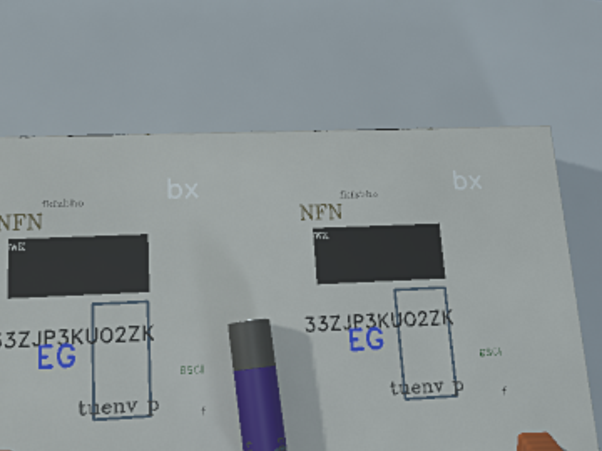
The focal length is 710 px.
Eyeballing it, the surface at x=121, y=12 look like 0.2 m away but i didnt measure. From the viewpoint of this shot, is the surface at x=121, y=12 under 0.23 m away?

No

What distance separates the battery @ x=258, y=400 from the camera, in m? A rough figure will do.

Around 0.23 m

